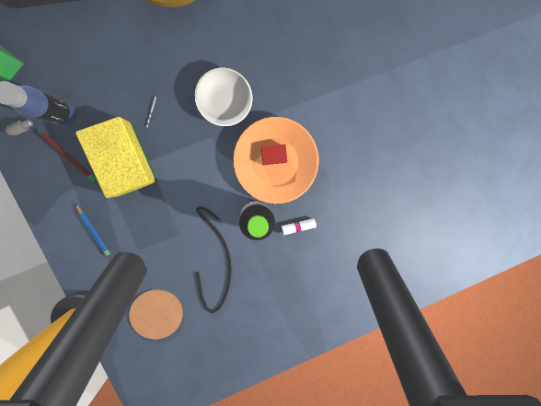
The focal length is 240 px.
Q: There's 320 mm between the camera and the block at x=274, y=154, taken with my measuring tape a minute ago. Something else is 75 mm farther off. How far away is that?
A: 395 mm
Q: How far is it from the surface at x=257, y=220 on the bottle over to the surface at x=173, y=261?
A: About 163 mm
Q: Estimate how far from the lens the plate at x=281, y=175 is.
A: About 339 mm
